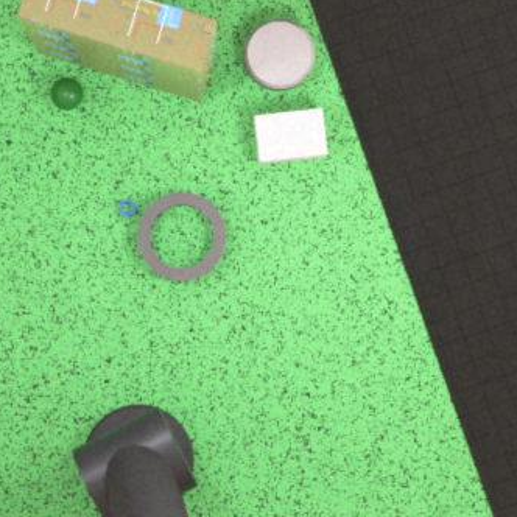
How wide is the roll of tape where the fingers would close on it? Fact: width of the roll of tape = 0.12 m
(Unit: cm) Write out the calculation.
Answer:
True size = 12.0 cm (your figure)
There's nothing to calculate: the width is 12.0 cm.
